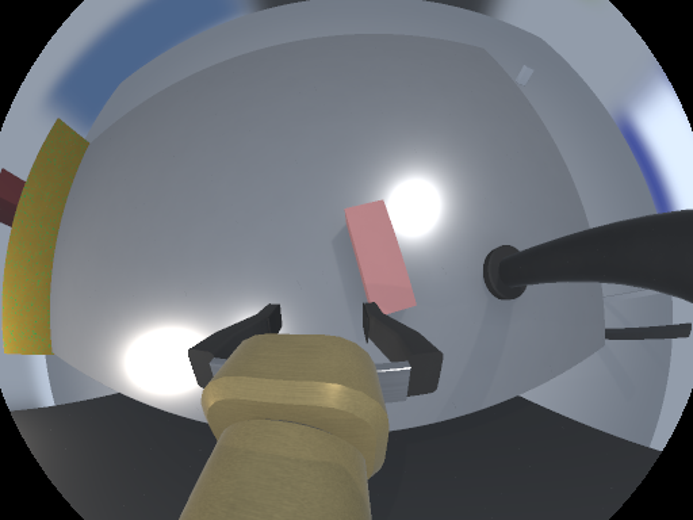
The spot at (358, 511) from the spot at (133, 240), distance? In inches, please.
Taking depth into account, the spot at (358, 511) and the spot at (133, 240) are 24.2 inches apart.
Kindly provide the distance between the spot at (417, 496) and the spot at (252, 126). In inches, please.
Measured point to point, the spot at (417, 496) and the spot at (252, 126) are 34.8 inches apart.
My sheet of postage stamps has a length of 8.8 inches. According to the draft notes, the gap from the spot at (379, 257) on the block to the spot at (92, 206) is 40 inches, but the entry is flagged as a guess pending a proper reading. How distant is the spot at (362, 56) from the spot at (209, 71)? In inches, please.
A straight line from the spot at (209, 71) to the spot at (362, 56) would be 21 inches long.
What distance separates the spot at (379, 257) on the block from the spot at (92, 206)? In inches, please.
A straight line from the spot at (379, 257) on the block to the spot at (92, 206) would be 36.7 inches long.
